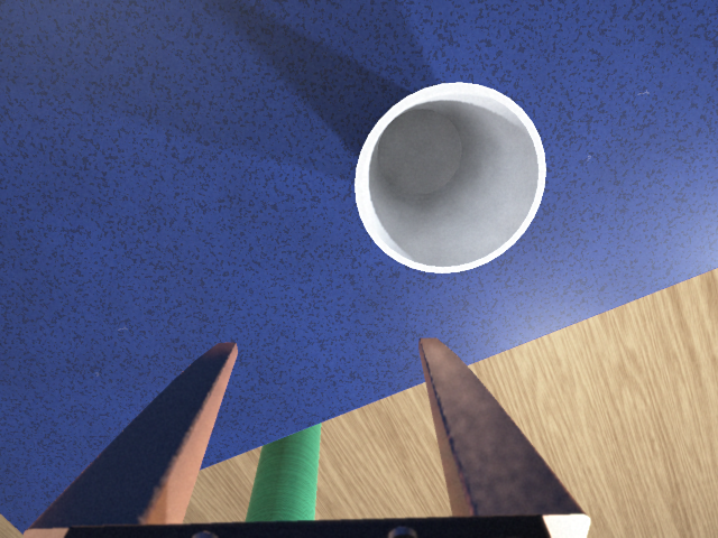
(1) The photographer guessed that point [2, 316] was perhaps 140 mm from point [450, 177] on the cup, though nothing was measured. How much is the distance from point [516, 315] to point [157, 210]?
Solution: 248 mm
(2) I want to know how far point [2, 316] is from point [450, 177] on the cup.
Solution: 311 mm
